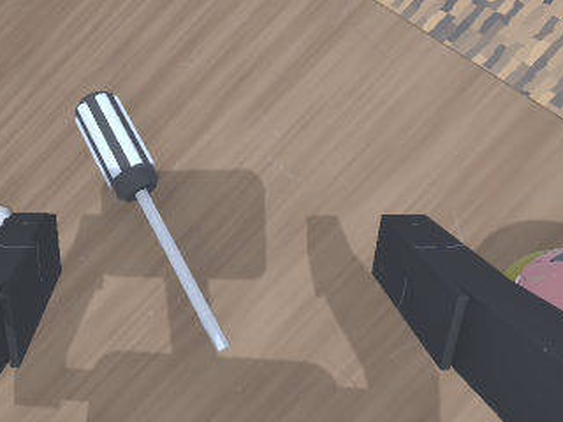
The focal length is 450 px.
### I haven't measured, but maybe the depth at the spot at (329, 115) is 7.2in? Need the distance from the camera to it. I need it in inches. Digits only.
8.9

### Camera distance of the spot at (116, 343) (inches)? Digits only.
8.4

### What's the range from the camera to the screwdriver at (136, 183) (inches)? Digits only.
7.9

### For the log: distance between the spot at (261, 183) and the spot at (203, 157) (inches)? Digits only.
1.3

